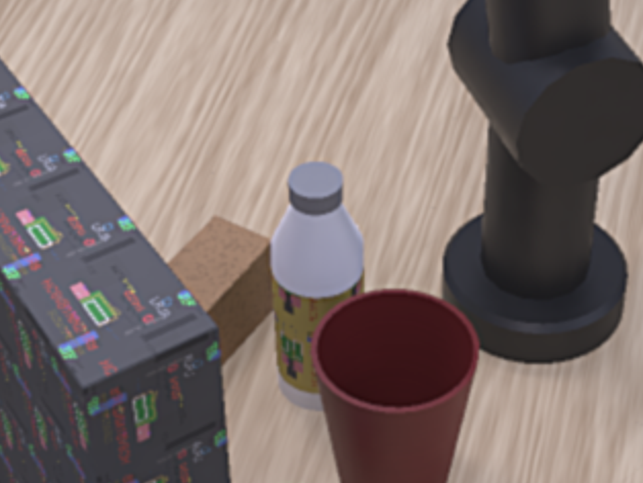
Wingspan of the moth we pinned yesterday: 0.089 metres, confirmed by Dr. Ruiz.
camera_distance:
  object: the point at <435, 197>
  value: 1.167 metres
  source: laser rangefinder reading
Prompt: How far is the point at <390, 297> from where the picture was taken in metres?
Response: 0.959 metres

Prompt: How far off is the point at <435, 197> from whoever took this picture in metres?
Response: 1.167 metres

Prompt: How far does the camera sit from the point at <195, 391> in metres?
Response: 0.683 metres

